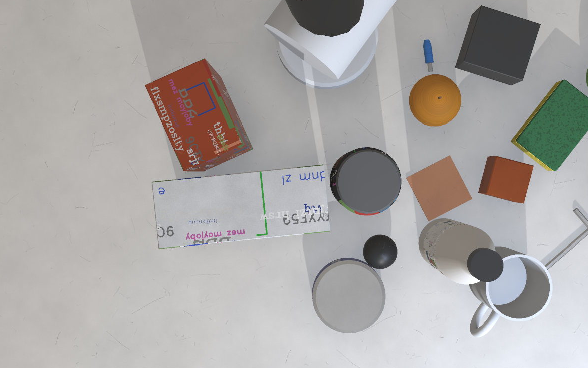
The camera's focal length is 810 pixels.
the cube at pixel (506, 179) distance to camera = 91.9 centimeters
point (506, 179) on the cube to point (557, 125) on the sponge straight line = 8.9 centimeters
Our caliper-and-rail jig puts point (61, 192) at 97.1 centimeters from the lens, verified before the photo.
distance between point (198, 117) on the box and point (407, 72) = 28.6 centimeters
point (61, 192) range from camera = 97.1 centimeters
